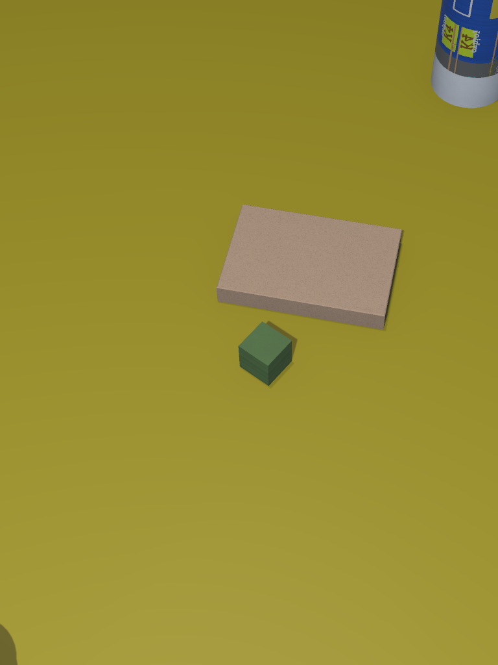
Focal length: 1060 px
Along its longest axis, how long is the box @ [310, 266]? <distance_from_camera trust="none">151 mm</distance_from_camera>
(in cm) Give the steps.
Distance from the camera ≈ 94.1 cm
Edges: (228, 251), (392, 279)
Span in pixels = √((392 - 228)² + (279 - 251)²) = 166 px
Physical span = distance from the camera · span in pixels / focal length = 94.1 · 166 / 1060 = 14.7 cm
